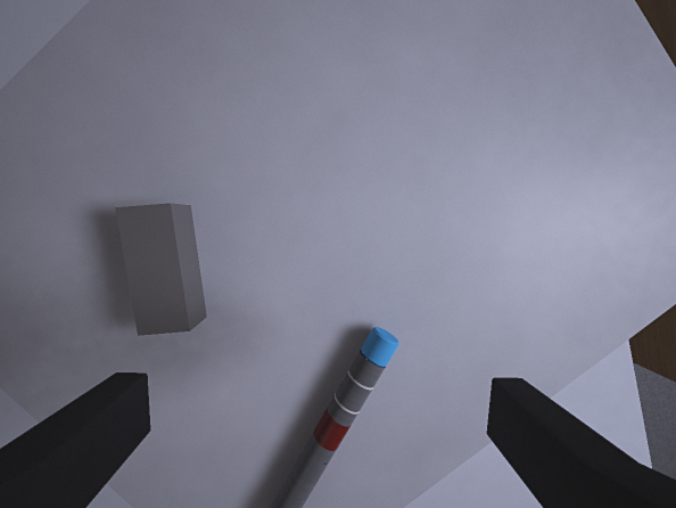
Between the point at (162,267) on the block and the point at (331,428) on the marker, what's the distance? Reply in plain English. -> Straight-line distance, the point at (162,267) on the block to the point at (331,428) on the marker: 11 cm.
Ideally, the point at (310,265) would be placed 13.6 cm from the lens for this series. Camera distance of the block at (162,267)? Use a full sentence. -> In camera coordinates, the block at (162,267) has a depth of 11.9 cm.
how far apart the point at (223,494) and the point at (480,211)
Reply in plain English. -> Straight-line distance, the point at (223,494) to the point at (480,211): 20.7 cm.
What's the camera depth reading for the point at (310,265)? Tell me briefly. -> The depth at the point at (310,265) is 14.1 cm.
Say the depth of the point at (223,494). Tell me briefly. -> The point at (223,494) sits 15.5 cm from the camera.
